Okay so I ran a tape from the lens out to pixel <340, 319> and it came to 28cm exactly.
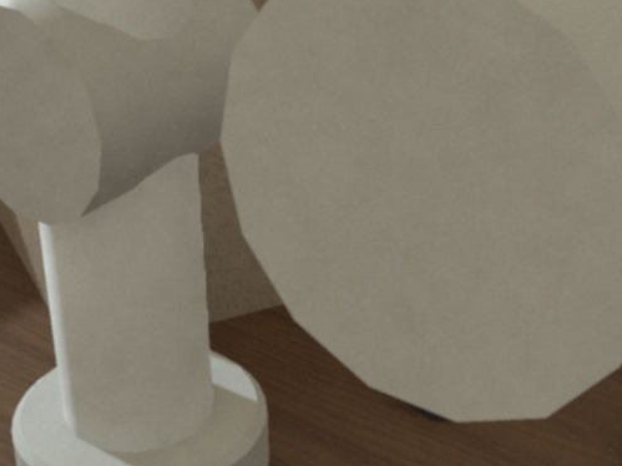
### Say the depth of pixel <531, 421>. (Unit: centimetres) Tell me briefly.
71.2cm.

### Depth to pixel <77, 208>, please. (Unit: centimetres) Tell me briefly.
54.3cm.

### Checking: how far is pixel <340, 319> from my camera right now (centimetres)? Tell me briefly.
The depth is 28cm.

